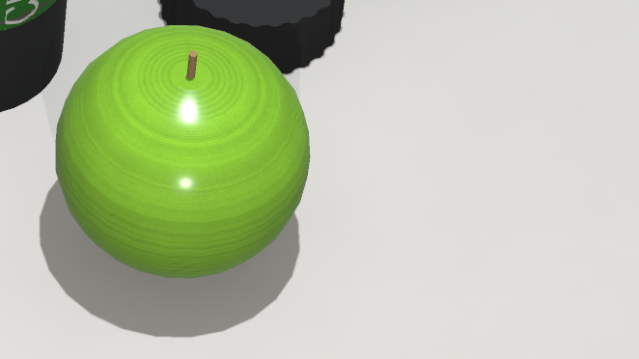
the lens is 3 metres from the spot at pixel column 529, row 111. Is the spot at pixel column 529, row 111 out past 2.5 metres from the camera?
yes
